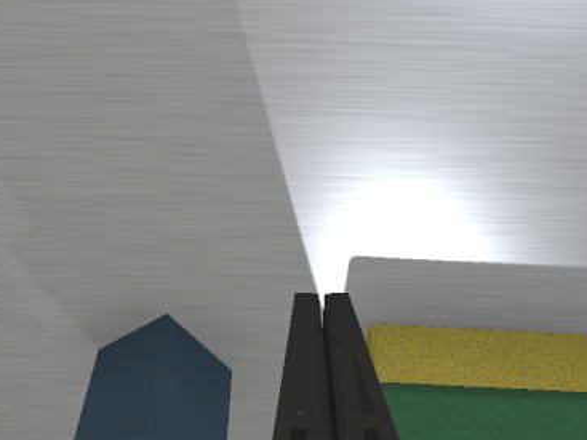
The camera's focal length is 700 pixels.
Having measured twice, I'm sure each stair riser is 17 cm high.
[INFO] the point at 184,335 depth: 34 cm.
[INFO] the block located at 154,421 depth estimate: 29 cm.
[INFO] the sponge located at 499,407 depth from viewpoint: 31 cm.
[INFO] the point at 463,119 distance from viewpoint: 27 cm.
